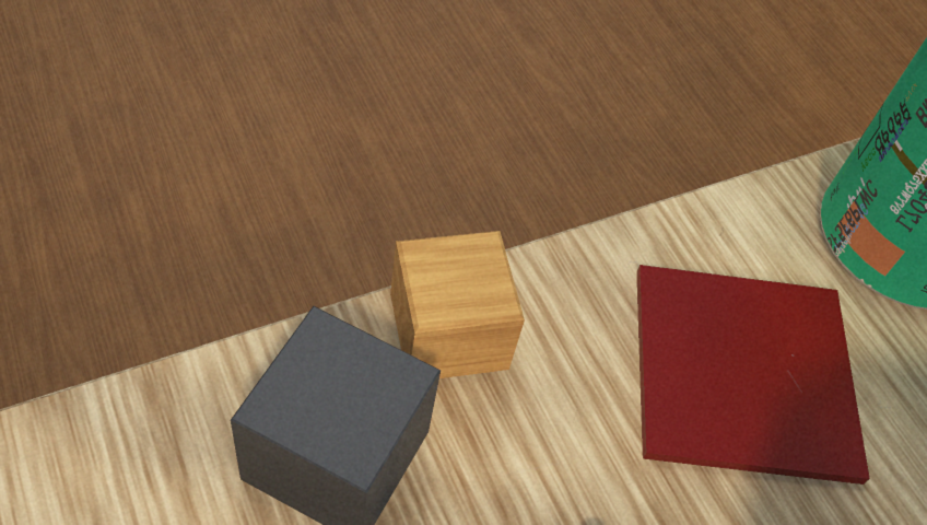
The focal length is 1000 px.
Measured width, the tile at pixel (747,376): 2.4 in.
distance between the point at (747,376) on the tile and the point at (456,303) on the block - 3.5 in
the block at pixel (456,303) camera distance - 10 in
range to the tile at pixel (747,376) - 11 in
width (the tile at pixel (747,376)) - 2.4 in
